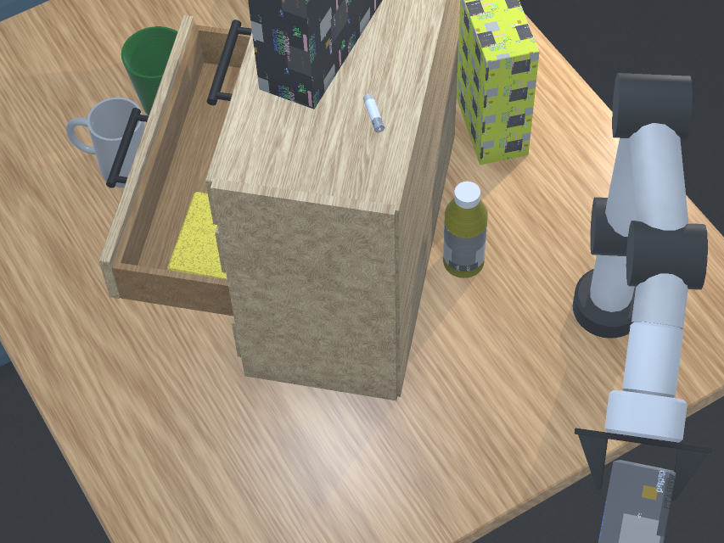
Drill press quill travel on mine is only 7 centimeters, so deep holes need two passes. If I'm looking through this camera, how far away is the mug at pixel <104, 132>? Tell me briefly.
Somewhere near 200 centimeters.
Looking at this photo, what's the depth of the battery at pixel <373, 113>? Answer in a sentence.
I'd estimate 156 centimeters.
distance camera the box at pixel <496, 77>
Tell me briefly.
Approximately 187 centimeters.
